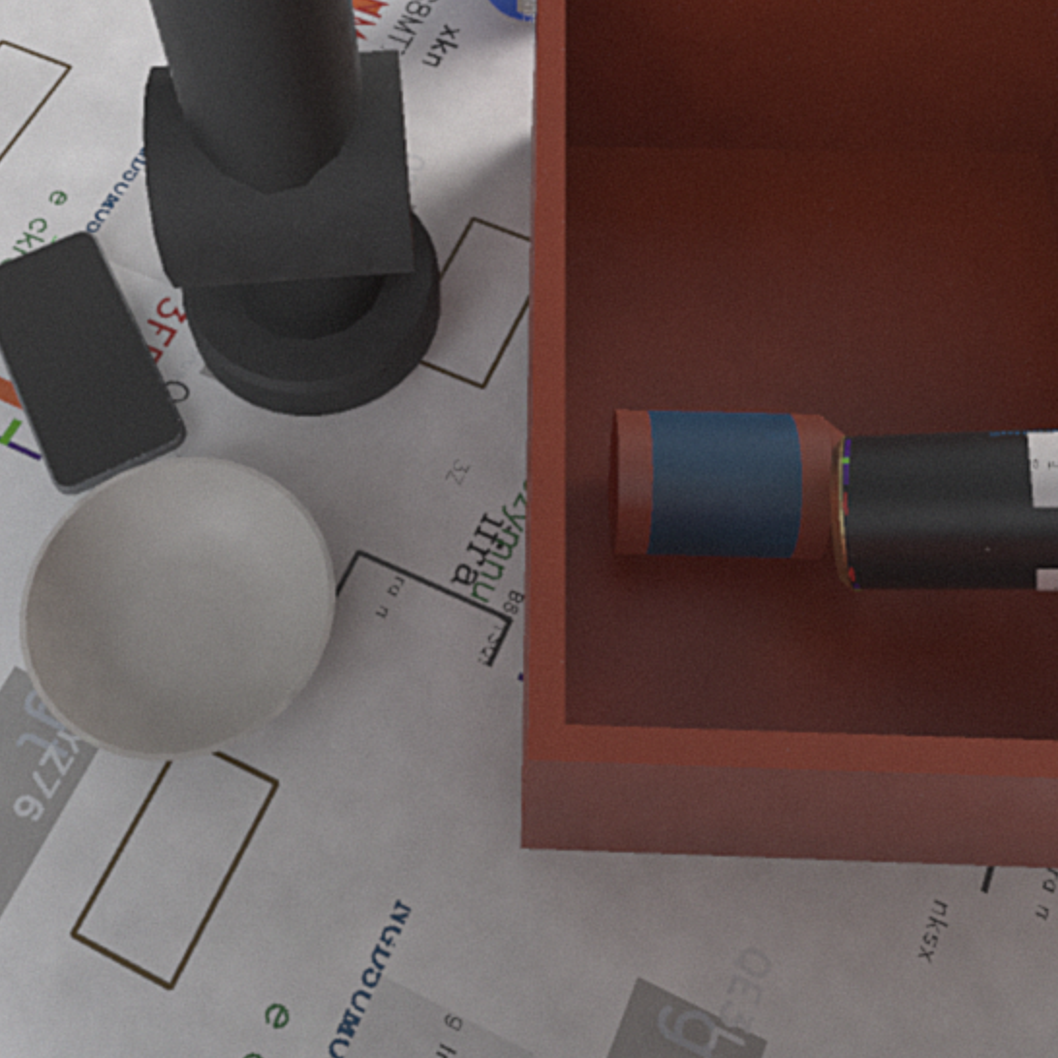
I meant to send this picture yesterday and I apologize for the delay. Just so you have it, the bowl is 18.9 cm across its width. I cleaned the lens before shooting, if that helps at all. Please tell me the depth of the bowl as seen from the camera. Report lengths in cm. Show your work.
Actual size = 18.9 cm (as stated)
Edge pixels: (20, 609), (334, 609)
Size in pixels = 334 - 20 = 314 px
Focal length: about 1410 px
Distance from the camera = focal length * actual size / size in pixels = 1410 * 18.9 / 314 = 84.9 cm
